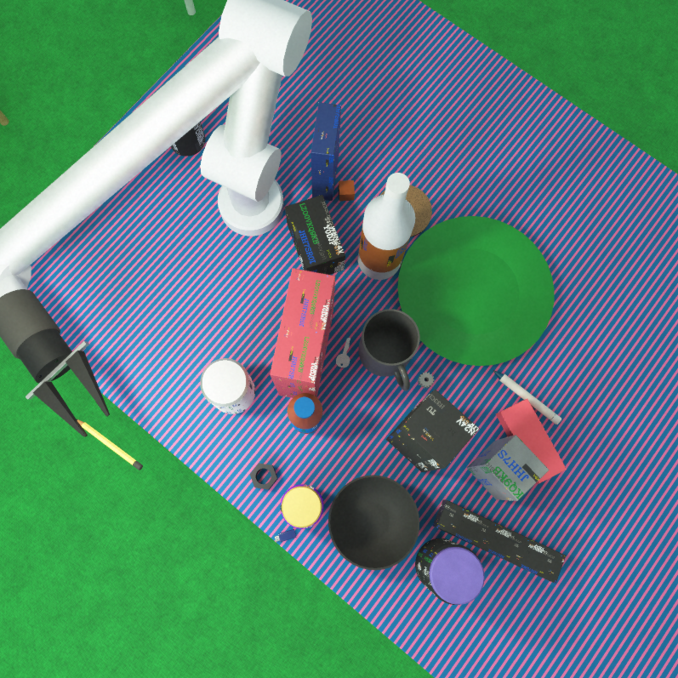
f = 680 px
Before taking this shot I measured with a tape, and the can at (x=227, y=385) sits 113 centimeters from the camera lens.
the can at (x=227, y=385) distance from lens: 113 centimeters
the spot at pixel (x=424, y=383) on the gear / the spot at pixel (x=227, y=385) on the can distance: 36 centimeters
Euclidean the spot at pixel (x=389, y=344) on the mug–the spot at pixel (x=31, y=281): 70 centimeters
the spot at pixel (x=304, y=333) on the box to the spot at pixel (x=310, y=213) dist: 30 centimeters
